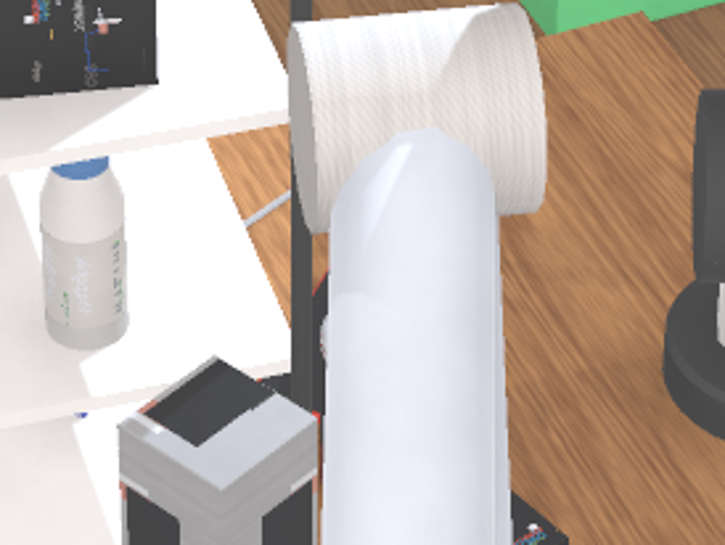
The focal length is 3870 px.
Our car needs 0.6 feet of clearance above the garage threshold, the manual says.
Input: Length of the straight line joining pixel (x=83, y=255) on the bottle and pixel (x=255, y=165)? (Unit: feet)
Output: 1.4 feet
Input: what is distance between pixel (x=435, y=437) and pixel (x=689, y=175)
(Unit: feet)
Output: 2.7 feet
